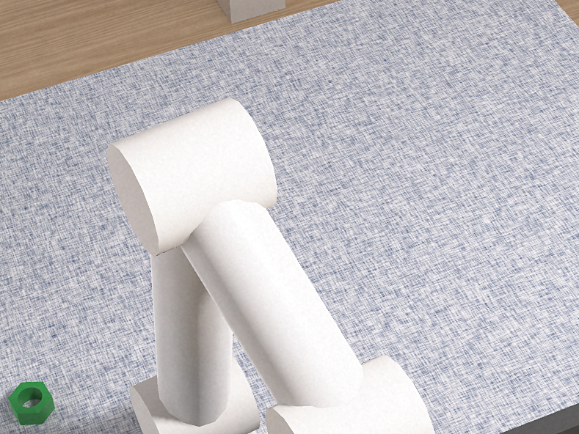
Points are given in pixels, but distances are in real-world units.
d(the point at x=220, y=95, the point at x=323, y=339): 81 centimeters
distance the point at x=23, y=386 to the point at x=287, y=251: 54 centimeters
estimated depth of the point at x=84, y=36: 332 centimeters
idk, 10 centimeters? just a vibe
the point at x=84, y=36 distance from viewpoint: 332 centimeters
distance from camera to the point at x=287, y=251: 101 centimeters
